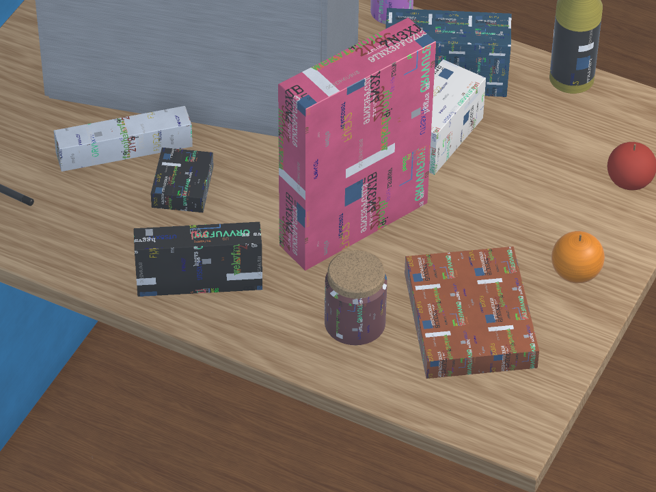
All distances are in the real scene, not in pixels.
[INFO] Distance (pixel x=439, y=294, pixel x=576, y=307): 0.2 m.
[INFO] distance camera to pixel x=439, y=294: 3.2 m.
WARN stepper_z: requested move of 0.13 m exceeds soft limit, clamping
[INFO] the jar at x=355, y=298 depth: 3.2 m.
